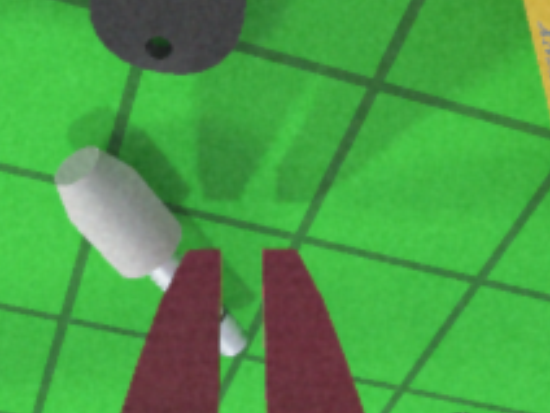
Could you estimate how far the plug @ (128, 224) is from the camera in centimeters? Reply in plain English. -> Estimated at 14.2 centimetres.
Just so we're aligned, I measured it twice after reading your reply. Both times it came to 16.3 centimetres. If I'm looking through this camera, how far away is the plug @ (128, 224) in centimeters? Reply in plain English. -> The depth is 16.3 centimetres.
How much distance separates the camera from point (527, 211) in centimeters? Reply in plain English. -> It's 17.9 centimetres away.
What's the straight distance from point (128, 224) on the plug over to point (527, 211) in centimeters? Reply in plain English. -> I get 8 centimetres.
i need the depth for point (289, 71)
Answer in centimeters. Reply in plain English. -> That's 15.6 centimetres.
